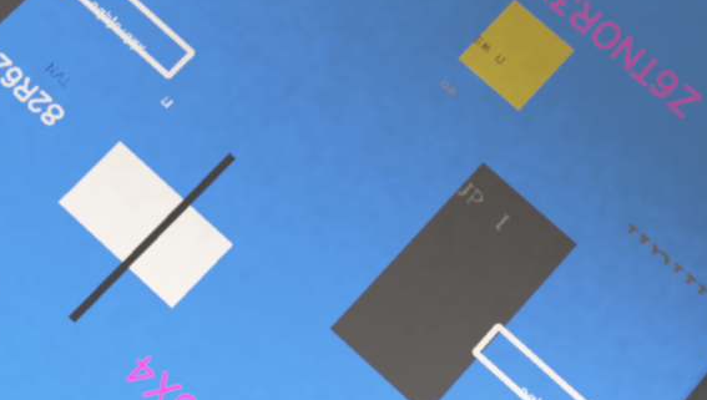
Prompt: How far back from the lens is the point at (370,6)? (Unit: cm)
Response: 24.2cm

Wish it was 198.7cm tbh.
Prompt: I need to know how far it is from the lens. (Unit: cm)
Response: 24.2cm

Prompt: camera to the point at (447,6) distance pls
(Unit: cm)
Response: 24.3cm

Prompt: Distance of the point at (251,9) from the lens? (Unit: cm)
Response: 24cm

